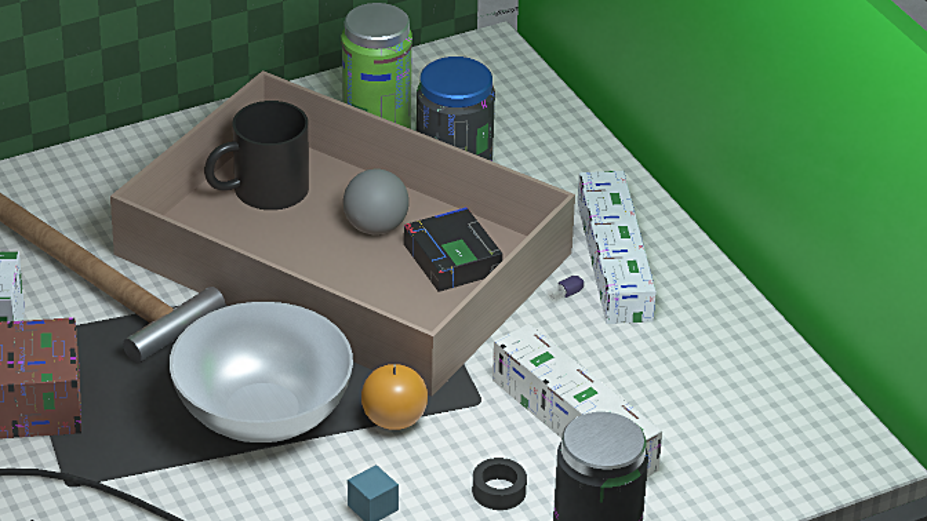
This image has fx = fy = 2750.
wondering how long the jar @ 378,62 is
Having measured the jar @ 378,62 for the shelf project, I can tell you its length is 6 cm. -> 6 cm
